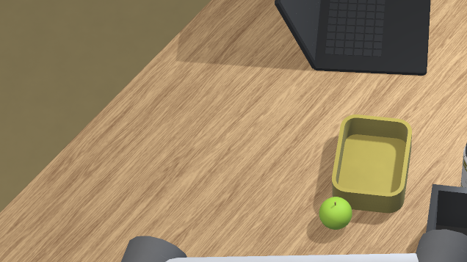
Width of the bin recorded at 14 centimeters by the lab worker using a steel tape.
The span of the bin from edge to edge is 14 centimeters.
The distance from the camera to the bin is 316 centimeters.
